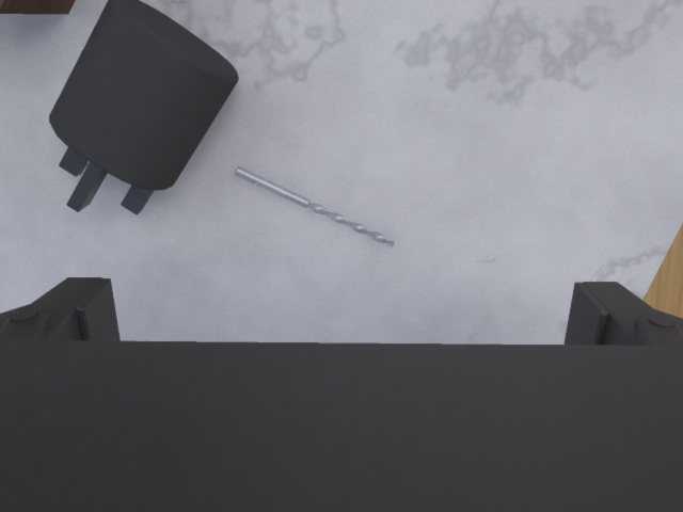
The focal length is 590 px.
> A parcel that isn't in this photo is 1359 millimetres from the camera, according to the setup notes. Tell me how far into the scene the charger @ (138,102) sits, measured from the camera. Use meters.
0.156 meters.
